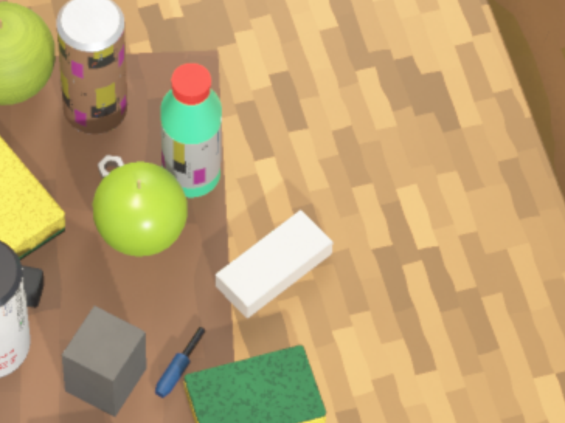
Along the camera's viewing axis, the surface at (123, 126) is 226 cm out.
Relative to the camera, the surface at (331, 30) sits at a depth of 231 cm.
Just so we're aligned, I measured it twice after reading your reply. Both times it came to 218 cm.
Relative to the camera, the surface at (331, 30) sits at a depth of 218 cm.
